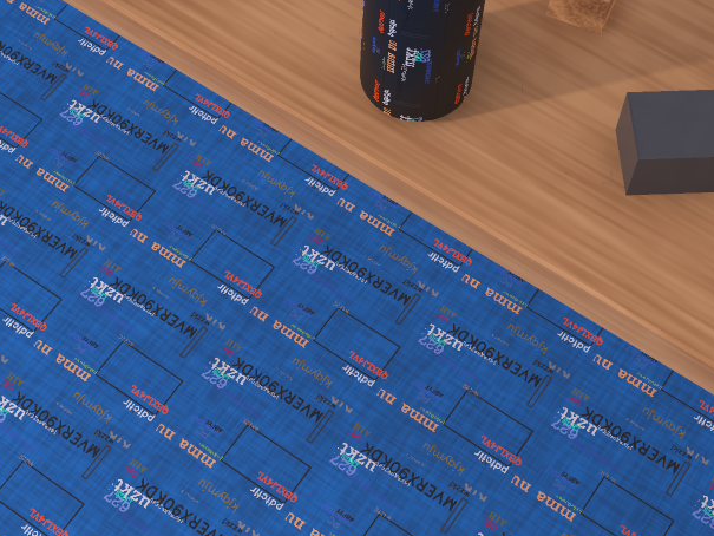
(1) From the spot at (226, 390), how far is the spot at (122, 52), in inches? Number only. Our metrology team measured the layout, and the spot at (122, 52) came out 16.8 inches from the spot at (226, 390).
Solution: 16.8
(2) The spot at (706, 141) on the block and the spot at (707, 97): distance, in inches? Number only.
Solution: 1
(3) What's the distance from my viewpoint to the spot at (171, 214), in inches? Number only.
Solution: 68.7
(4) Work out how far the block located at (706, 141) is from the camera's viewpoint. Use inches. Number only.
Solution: 32.2
